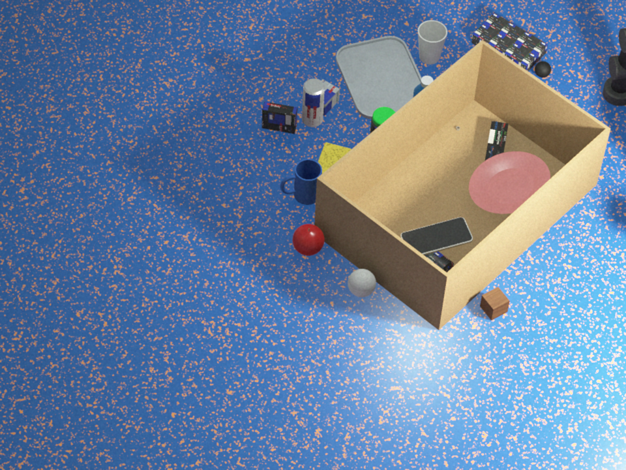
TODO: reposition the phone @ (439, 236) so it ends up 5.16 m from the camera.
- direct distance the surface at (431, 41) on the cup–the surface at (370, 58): 0.16 m
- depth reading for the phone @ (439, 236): 4.69 m
